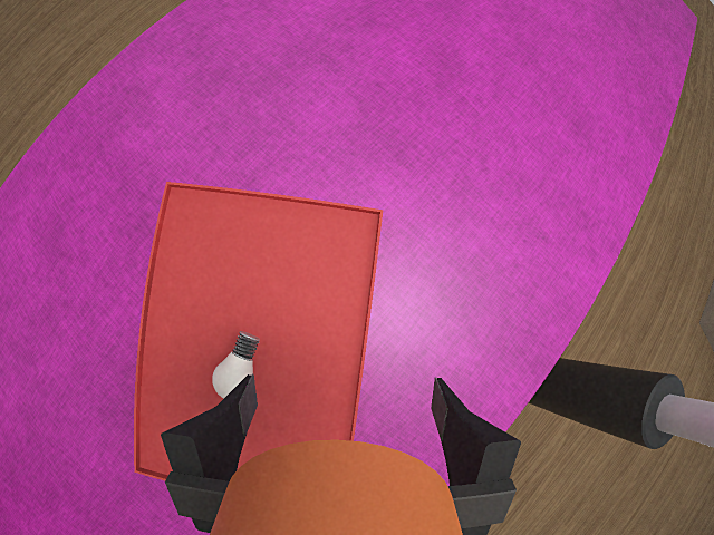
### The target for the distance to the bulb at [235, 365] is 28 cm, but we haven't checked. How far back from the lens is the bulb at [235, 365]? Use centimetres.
Approx. 24.4 cm.

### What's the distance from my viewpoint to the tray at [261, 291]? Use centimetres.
Approx. 27.7 cm.

